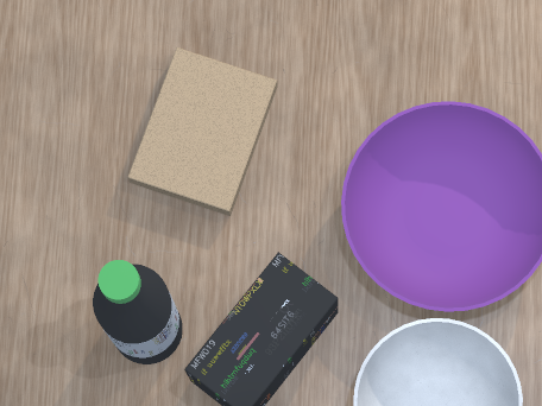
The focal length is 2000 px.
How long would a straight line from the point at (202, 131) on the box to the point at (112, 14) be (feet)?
0.5

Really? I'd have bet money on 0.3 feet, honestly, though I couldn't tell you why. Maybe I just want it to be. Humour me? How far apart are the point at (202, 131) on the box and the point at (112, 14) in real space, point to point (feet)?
0.5

